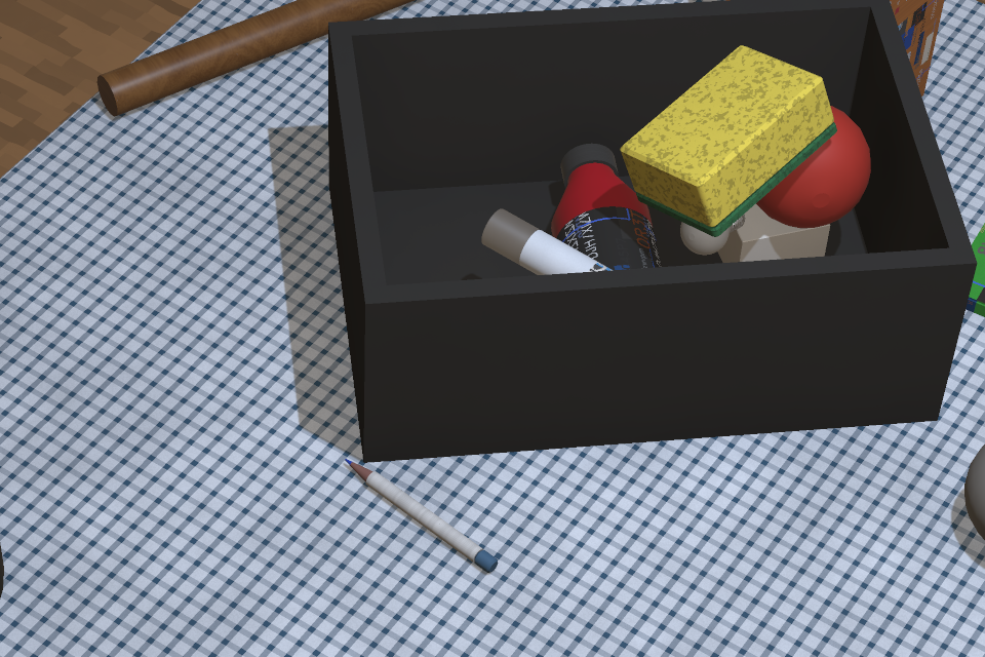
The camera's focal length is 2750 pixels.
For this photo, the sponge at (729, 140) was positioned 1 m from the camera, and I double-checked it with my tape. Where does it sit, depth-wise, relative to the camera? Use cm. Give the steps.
Distance = 100.0 cm (as stated)
So the depth is 100.0 cm.
